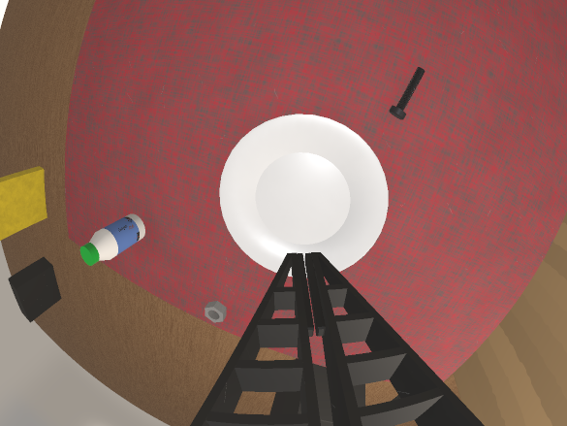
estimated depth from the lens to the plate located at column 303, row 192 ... 12 inches.
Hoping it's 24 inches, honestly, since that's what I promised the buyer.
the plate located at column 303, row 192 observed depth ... 12 inches.
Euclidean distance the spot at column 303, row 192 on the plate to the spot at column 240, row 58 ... 7 inches.
